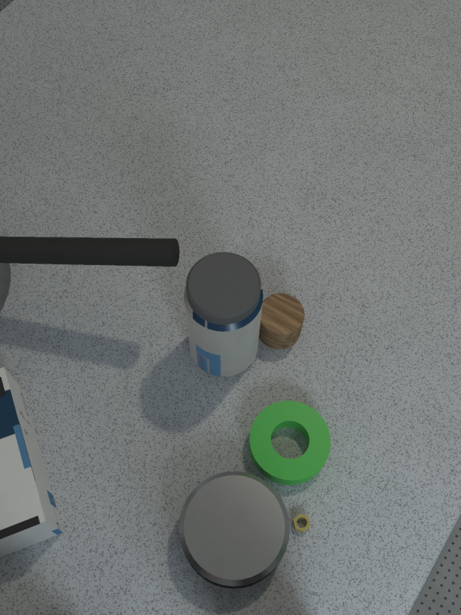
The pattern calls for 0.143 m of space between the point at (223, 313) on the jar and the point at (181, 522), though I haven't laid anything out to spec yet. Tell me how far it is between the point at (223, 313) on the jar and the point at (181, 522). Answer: About 0.165 m
